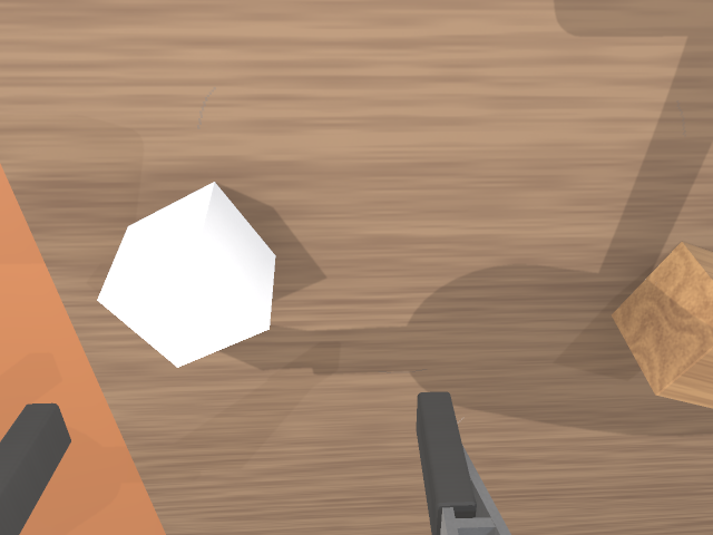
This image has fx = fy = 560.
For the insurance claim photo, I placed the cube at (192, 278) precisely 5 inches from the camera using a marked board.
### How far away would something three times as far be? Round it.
15 inches.

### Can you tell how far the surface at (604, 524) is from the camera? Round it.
Approx. 11 inches.

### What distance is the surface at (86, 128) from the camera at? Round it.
Approx. 5 inches.

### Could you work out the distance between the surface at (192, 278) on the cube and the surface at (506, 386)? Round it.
Approx. 5 inches.

